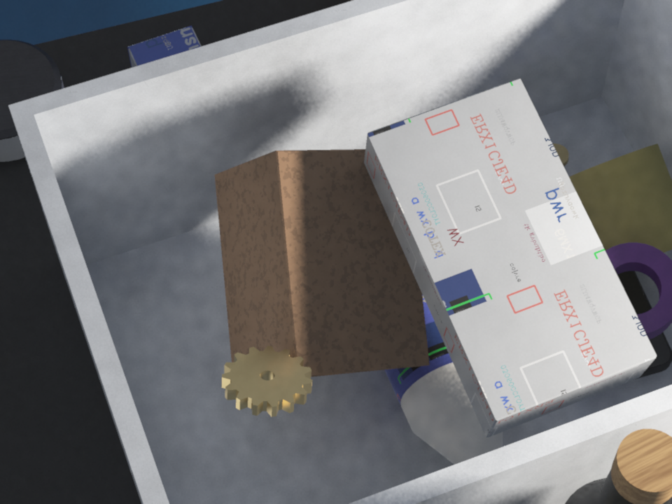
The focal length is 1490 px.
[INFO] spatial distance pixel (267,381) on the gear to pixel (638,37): 13.8 inches
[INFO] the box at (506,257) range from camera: 30.7 inches
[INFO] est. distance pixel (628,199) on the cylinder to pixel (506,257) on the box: 6 inches
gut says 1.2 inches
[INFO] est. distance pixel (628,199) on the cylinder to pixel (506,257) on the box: 6 inches
